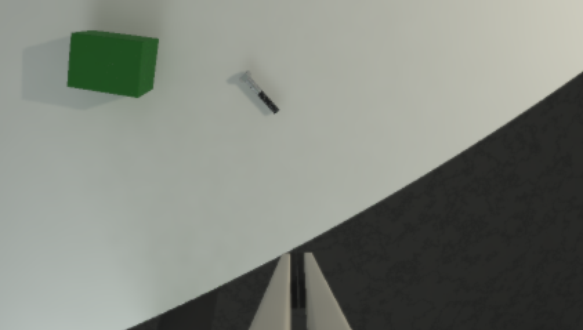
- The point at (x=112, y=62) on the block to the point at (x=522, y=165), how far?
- 1.56 metres.
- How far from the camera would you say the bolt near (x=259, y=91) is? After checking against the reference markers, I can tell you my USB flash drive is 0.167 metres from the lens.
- 0.421 metres.
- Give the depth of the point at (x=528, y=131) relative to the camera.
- 1.427 metres.
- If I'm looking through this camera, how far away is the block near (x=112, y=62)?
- 0.364 metres.
